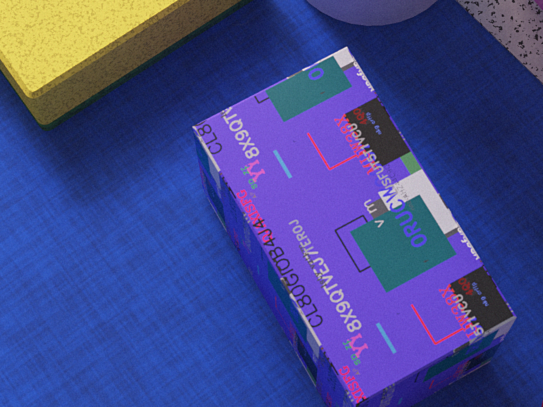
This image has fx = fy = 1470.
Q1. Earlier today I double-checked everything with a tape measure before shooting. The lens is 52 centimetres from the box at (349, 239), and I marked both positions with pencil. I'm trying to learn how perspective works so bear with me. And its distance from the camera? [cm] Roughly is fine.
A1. The distance between the lens and the box at (349, 239) is 52 centimetres.

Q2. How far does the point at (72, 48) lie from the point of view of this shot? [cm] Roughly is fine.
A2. The point at (72, 48) sits 58 centimetres from the camera.

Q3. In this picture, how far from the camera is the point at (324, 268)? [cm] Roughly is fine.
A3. Seen from the camera, the point at (324, 268) lies at a depth of 52 centimetres.

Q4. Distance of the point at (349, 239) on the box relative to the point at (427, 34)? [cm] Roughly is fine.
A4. The Euclidean distance from the point at (349, 239) on the box to the point at (427, 34) measures 14 centimetres.

